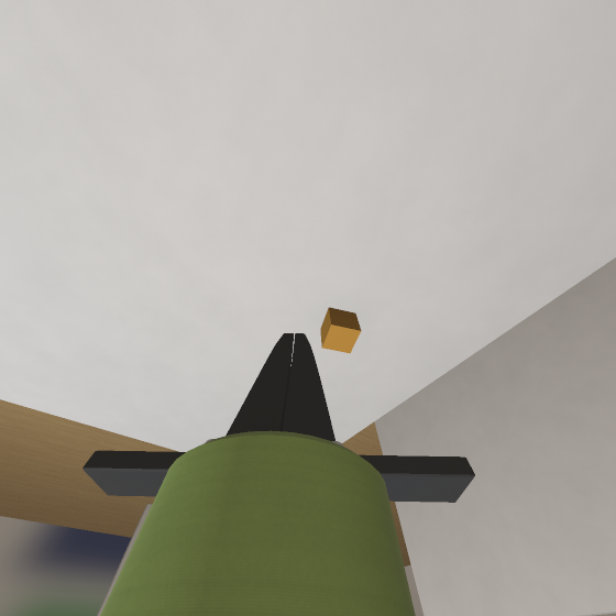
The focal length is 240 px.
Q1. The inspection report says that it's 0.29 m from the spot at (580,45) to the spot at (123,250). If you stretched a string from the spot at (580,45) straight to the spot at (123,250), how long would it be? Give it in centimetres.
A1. 29

